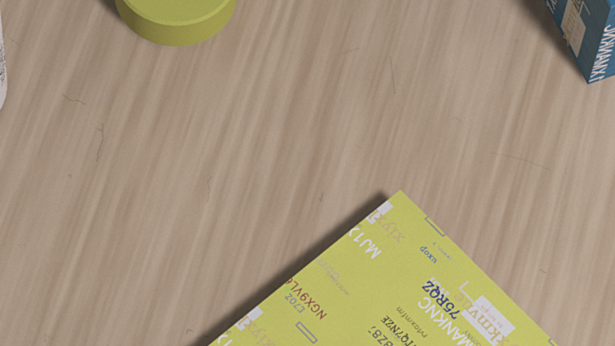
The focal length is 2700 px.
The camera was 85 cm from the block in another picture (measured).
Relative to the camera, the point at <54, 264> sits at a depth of 108.7 cm.
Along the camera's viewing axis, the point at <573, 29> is 112.9 cm out.
